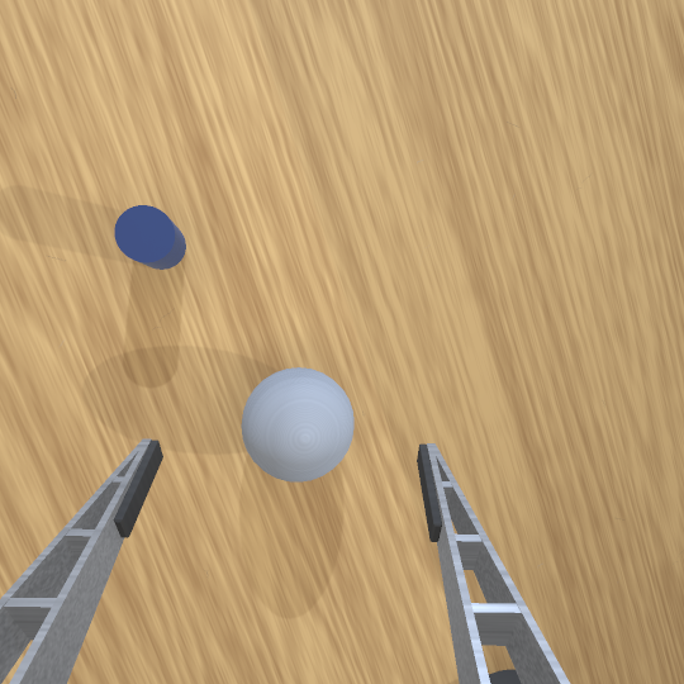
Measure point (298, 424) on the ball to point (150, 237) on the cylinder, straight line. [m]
0.13
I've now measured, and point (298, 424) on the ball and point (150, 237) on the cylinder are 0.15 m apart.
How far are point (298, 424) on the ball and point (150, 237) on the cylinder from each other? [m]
0.15
